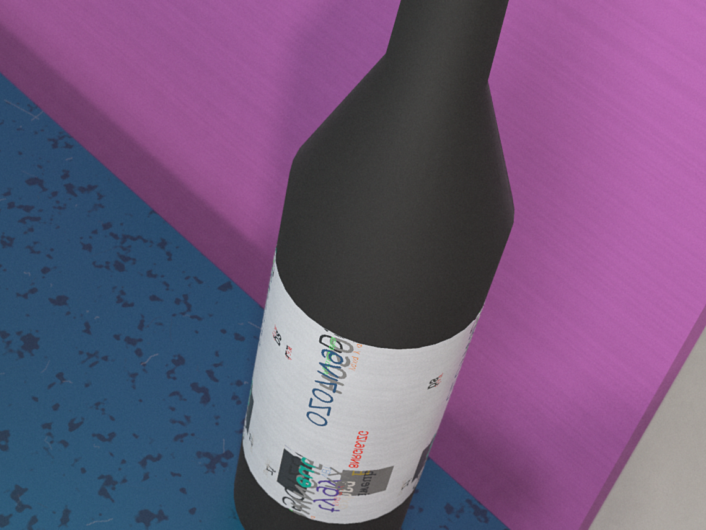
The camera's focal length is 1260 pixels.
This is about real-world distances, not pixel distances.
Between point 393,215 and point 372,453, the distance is 116 mm.
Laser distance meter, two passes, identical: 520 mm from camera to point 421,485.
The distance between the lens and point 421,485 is 520 mm.
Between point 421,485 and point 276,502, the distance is 82 mm.
